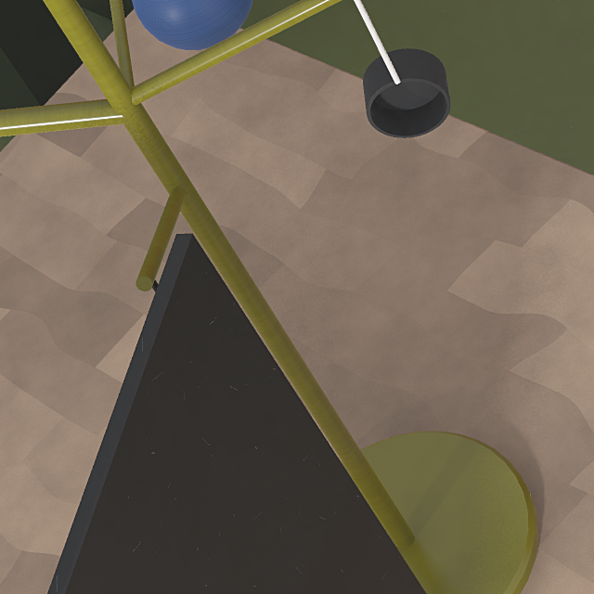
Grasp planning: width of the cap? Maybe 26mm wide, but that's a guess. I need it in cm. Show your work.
Distance from the camera ≈ 99.3 cm
Opposite edges: (365, 98), (447, 88)
Size in pixels = √((447 - 365)² + (98 - 88)²) = 83 px
Focal length ≈ 2150 px
Real size = distance from the camera · size in pixels / focal length = 99.3 · 83 / 2150 = 3.8 cm
